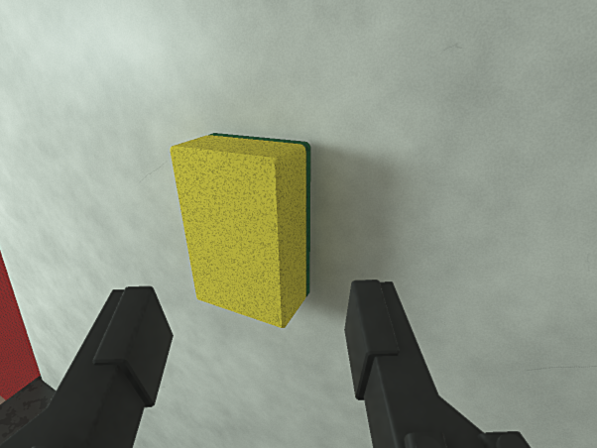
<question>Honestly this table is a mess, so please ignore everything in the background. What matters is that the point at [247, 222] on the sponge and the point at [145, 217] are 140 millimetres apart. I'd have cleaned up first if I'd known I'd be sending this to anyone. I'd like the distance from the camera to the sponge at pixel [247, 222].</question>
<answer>Roughly 184 millimetres.</answer>
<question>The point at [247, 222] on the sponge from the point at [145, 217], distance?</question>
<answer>140 millimetres.</answer>
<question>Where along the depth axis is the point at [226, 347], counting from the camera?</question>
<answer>Roughly 309 millimetres.</answer>
